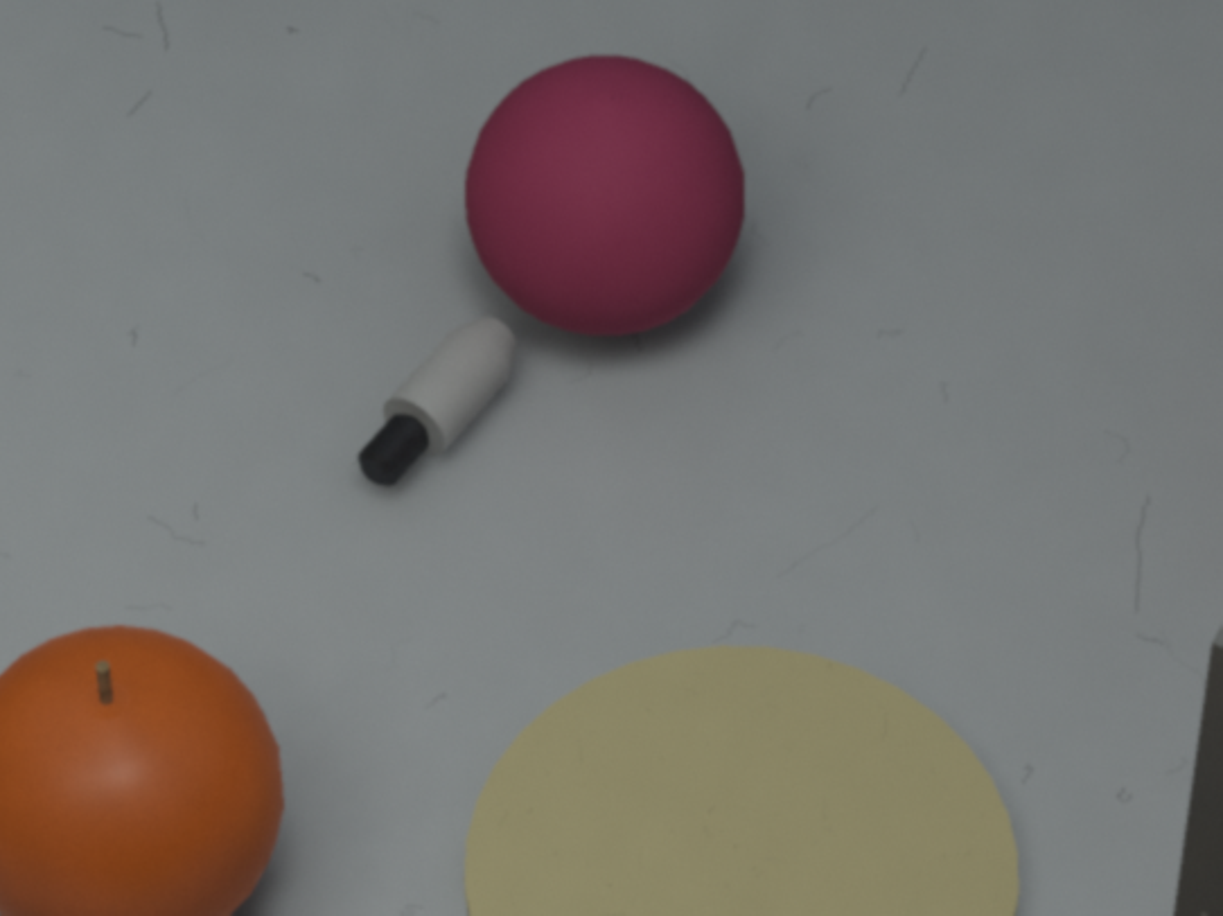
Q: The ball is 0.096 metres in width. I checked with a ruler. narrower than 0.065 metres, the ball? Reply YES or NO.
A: NO
